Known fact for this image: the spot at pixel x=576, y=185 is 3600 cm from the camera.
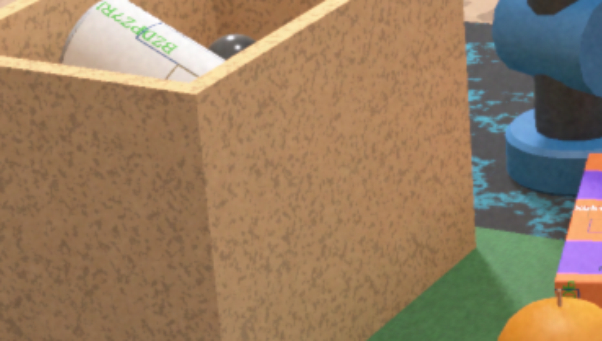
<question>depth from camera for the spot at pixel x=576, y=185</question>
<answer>About 155 cm, going by the photo. Is 3600 cm a typo?</answer>
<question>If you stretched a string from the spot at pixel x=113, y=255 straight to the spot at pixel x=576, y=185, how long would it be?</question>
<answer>I get 42 cm.</answer>
